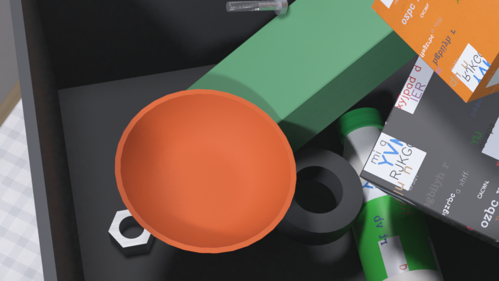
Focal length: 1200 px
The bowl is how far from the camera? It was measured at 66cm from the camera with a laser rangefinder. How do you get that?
Distance from the camera ≈ 66.0 cm (your figure)
There's nothing to calculate: the depth is 66.0 cm.
